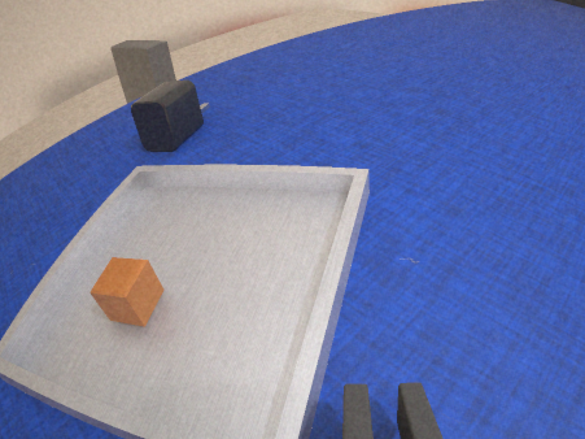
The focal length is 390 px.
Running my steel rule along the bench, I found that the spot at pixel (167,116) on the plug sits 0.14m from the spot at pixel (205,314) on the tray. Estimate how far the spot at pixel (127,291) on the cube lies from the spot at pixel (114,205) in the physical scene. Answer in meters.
0.078
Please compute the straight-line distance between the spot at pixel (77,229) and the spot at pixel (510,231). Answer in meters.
0.213
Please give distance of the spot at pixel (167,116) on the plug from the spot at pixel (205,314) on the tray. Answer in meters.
0.14
